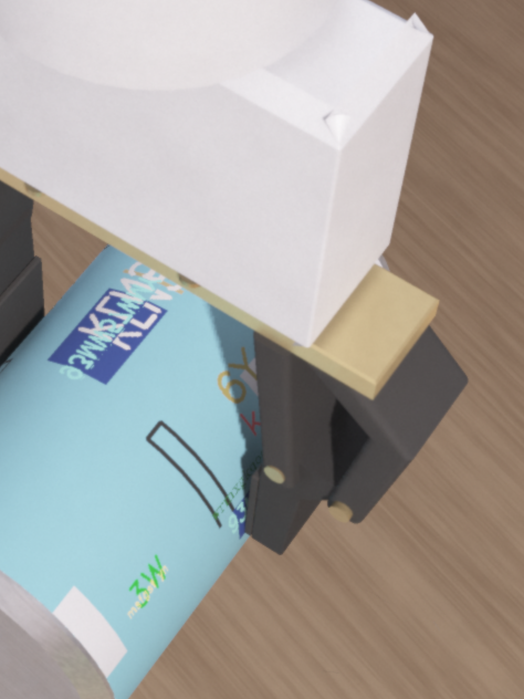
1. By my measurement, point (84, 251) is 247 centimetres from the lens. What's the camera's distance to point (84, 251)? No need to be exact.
247 centimetres
